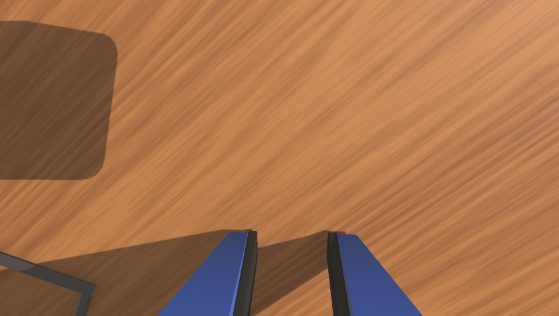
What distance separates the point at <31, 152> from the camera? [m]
around 0.102 m
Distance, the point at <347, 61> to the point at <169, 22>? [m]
around 0.04 m
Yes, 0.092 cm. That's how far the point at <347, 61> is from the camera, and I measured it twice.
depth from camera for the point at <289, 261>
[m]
around 0.112 m
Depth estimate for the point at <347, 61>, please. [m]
0.092 cm can't be right. It looks like about 0.092 m.
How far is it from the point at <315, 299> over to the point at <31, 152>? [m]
around 0.084 m
